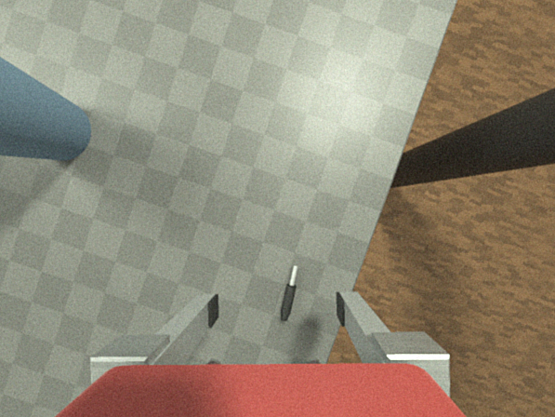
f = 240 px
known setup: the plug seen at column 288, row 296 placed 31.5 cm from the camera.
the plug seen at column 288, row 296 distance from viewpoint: 31.5 cm
